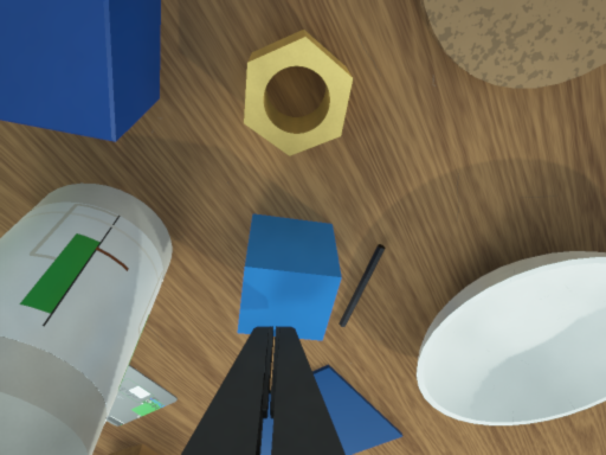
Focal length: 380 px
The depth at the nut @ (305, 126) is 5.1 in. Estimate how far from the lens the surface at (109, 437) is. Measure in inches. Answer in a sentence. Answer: The camera is 10.2 in from the surface at (109, 437).
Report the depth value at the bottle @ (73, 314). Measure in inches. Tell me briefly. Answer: Depth: 4.2 in.
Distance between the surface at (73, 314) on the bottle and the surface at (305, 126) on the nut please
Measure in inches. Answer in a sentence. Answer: It comes to 3.6 in.
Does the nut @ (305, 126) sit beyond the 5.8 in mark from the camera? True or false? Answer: False
